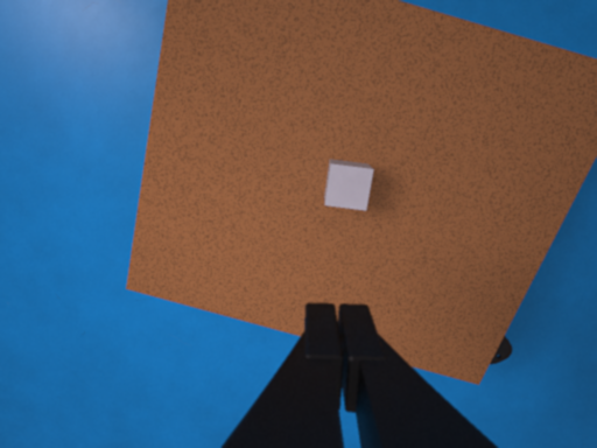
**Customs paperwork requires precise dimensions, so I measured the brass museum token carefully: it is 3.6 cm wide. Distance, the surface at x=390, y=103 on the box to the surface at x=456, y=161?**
4.9 cm

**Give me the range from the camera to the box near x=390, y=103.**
19.2 cm

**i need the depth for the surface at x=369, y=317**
9.5 cm

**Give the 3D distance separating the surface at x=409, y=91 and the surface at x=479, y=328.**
15.1 cm

